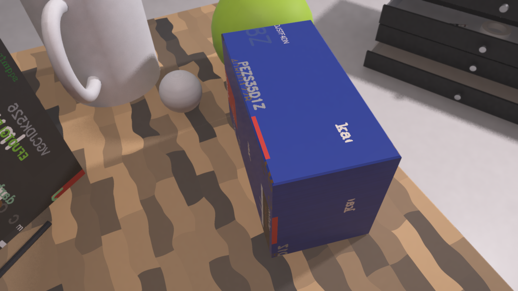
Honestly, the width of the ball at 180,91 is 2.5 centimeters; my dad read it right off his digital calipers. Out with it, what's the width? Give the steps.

Real size = 2.5 cm (as stated)
No estimate is needed, so the answer is 2.5 cm.
